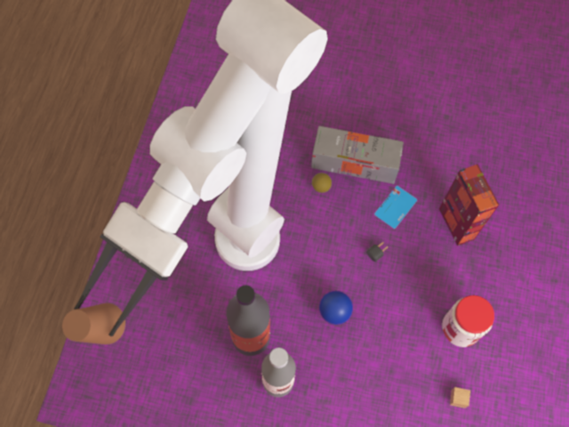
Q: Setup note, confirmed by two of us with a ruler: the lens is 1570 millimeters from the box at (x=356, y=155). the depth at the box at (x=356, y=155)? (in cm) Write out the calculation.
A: Depth = 157.0 cm (your figure)
No estimate is needed, so the answer is 157.0 cm.
